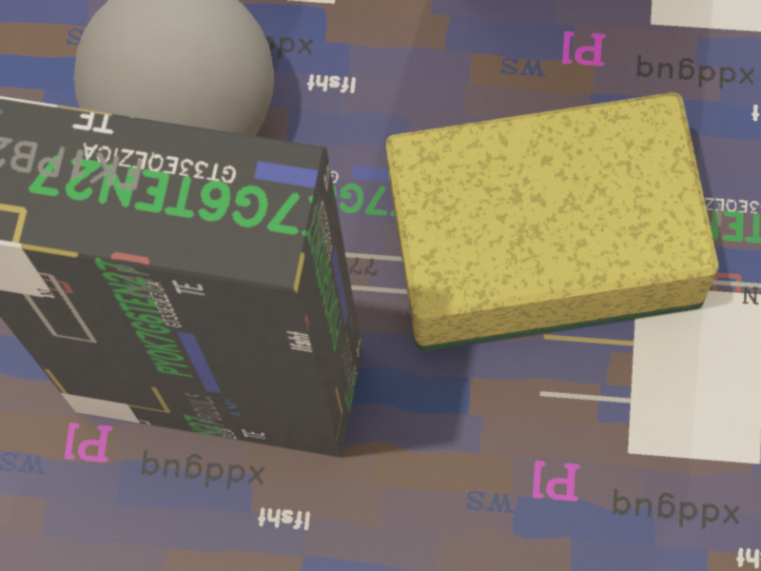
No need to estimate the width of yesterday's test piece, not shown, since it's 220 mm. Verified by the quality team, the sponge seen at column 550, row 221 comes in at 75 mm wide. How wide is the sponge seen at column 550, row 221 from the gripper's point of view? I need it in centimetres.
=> 7.5 centimetres
